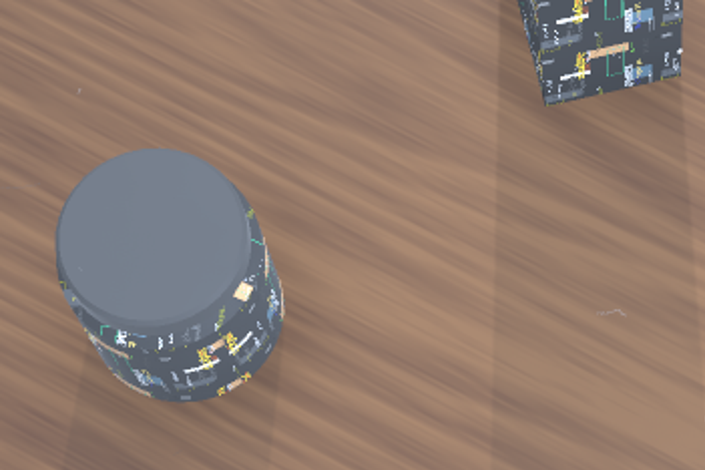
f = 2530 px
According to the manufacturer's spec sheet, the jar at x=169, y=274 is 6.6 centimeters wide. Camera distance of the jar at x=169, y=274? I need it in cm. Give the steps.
Actual size = 6.6 cm (from the question)
Edges: (79, 320), (260, 229)
Size in the image = √((260 − 79)² + (320 − 229)²) = 203 px
Distance from the camera = focal length × actual size / size in the image = 2530 × 6.6 / 203 = 82.3 cm
